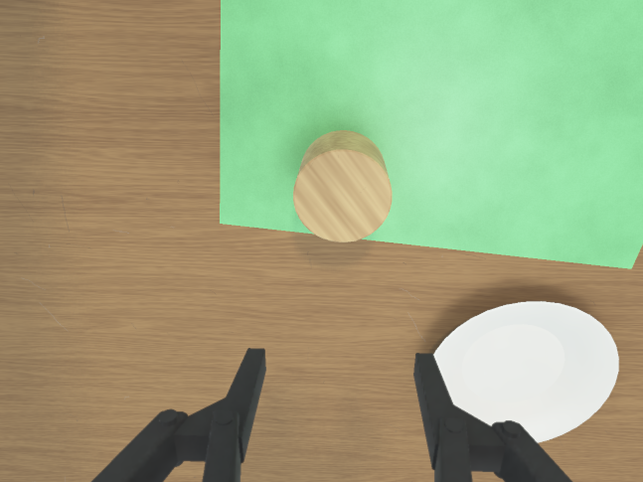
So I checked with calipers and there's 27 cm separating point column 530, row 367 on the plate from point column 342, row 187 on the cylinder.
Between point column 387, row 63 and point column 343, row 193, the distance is 10 cm.
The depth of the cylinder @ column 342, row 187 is 29.5 cm.
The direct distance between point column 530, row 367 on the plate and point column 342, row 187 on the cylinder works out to 27 cm.
